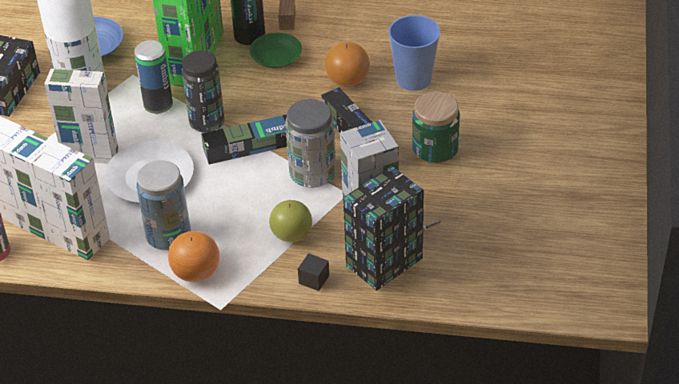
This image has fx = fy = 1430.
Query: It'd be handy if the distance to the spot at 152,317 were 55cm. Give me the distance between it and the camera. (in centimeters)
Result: 331cm from the camera.
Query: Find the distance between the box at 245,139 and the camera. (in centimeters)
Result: About 245cm.
